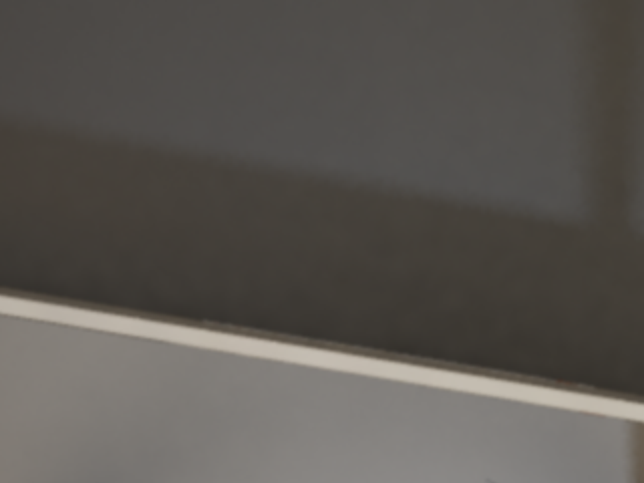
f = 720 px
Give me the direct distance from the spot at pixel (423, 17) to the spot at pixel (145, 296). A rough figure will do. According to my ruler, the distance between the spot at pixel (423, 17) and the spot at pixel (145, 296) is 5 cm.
5 cm

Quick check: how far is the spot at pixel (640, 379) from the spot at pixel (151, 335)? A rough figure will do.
6 cm

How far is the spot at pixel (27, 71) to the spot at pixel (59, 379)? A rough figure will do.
4 cm

